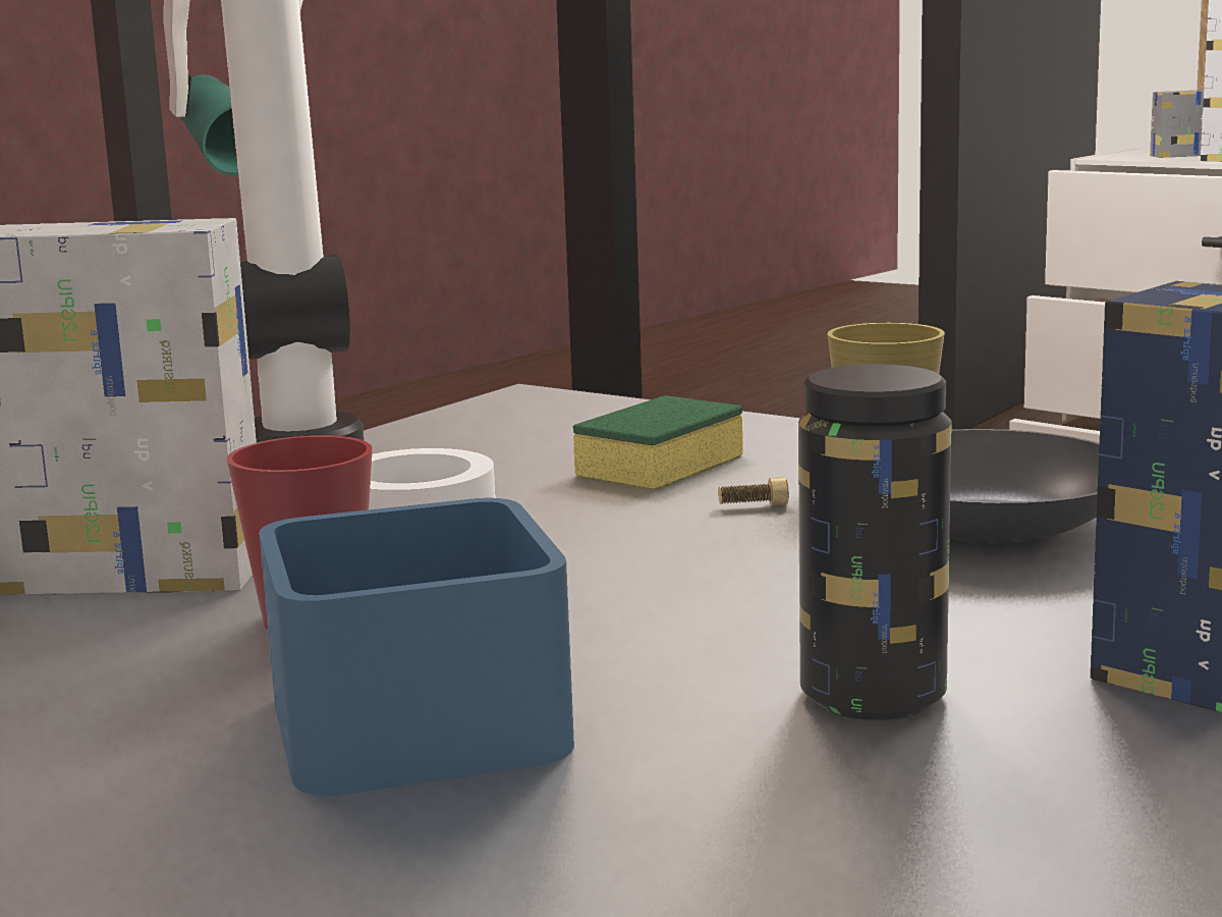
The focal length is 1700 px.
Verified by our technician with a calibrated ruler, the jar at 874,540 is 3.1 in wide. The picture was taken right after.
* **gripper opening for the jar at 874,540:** 3.1 in
